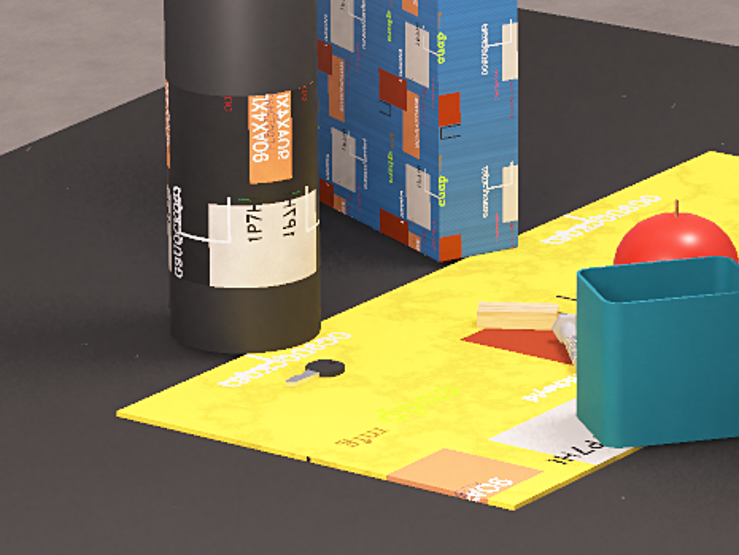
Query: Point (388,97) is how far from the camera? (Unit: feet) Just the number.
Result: 14.6
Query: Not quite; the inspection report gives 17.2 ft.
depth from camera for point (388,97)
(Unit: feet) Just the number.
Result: 17.2
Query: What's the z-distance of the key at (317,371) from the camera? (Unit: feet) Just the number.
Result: 16.4
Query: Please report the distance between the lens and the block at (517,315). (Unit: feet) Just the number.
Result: 16.7
